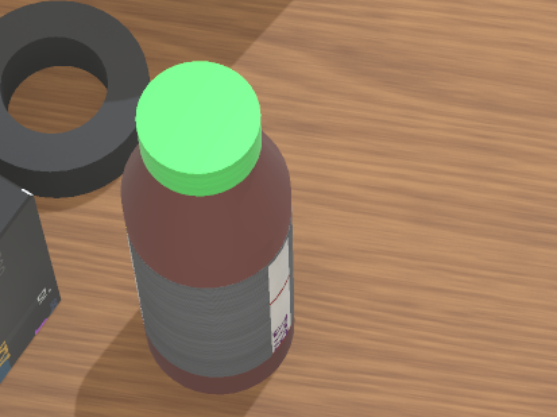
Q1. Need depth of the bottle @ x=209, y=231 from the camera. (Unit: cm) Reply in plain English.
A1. Maybe 60.5 cm.

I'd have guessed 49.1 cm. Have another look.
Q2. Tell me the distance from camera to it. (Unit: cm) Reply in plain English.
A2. About 60.5 cm from the camera.

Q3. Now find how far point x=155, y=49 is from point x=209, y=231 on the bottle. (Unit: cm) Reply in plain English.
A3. I get 15.5 cm.

